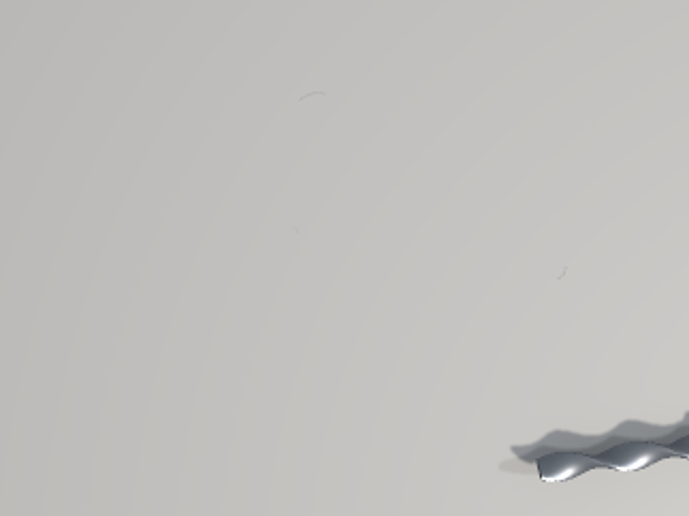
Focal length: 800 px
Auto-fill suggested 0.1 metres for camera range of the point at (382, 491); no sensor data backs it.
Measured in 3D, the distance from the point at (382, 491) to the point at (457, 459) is 0.03 metres.
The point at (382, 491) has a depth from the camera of 0.26 metres.
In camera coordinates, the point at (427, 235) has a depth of 0.26 metres.
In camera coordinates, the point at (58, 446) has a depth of 0.27 metres.
